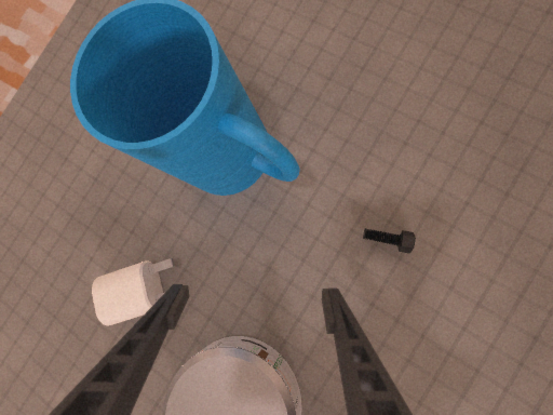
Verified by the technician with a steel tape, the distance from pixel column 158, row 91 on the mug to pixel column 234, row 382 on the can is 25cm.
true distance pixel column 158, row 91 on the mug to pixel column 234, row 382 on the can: 25cm
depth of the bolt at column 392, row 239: 28.1cm
